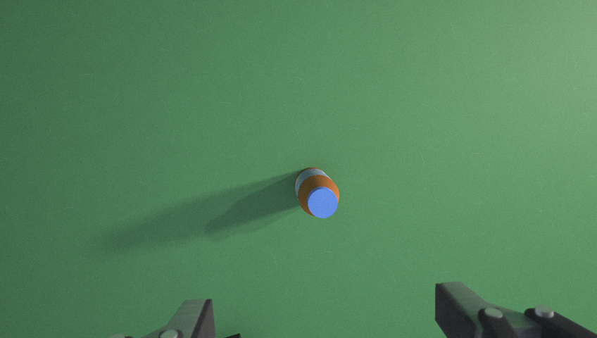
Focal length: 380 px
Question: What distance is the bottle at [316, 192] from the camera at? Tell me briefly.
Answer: 14.9 in, roughly.

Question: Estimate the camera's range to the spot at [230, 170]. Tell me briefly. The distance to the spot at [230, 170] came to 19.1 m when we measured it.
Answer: About 19.1 in, going by the photo. Is 19.1 m a typo?

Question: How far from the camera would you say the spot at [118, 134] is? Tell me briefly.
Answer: That's 18.5 in.

